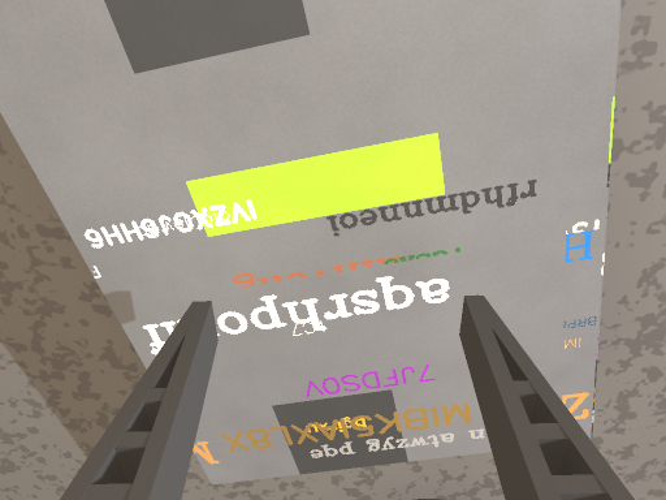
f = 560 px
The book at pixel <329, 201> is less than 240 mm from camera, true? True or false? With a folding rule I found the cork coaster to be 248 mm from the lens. true
